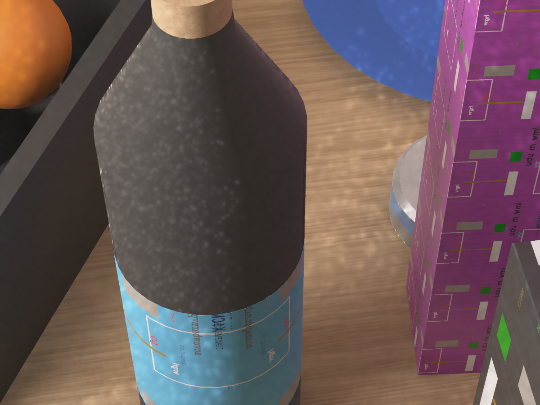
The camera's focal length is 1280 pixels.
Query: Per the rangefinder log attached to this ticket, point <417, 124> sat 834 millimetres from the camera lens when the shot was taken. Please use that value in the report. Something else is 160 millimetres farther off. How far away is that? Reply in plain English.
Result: It works out to 994 millimetres.
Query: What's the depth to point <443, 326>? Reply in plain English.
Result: That's 678 millimetres.
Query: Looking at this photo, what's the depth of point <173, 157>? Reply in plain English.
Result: Depth: 491 millimetres.
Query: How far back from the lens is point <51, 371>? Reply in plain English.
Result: 721 millimetres.
